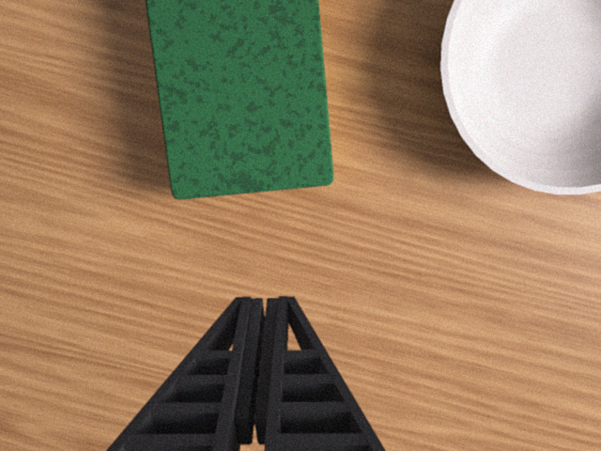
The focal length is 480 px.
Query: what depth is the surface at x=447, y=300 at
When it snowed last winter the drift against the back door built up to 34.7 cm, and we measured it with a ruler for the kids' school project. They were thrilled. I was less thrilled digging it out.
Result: Around 24.4 cm.
